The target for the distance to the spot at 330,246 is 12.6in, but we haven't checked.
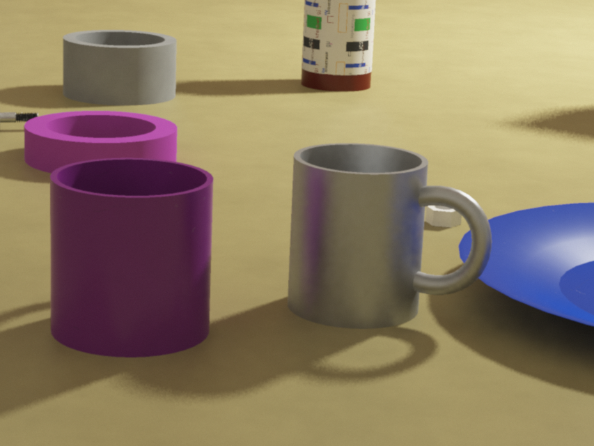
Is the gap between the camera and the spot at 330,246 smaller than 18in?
No
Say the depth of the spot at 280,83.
Approx. 53.8in
